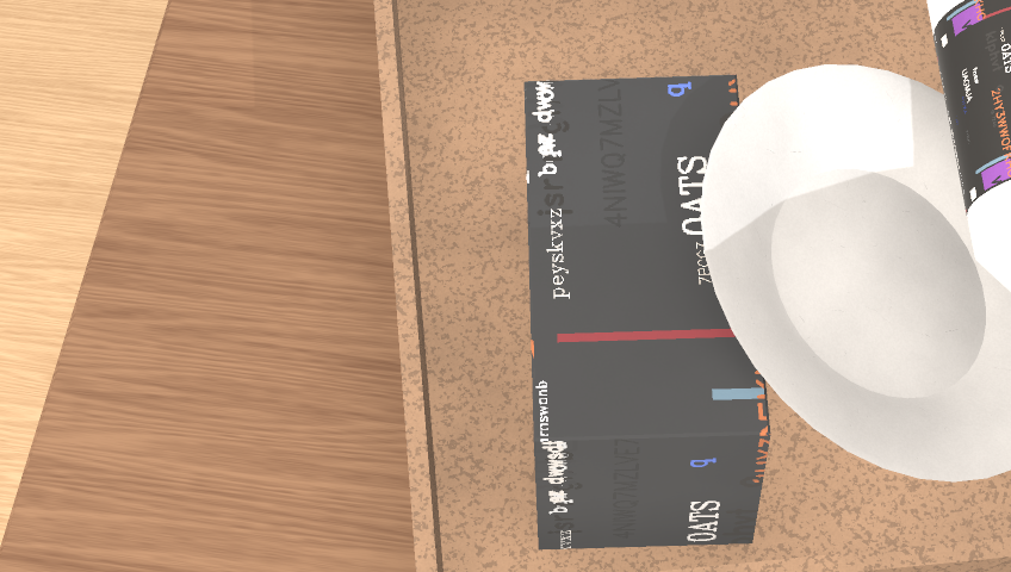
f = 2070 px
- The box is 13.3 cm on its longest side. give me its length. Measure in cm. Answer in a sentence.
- The overall length of the box works out to 13.3 cm.
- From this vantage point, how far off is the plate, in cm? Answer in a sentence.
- The distance from the camera to the plate is 57.7 cm.
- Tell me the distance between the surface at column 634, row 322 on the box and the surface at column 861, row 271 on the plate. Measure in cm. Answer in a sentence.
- The 3D distance between the surface at column 634, row 322 on the box and the surface at column 861, row 271 on the plate comes to 7.2 cm.
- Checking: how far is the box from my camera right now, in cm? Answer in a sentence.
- The range from the camera to the box is 54.8 cm.
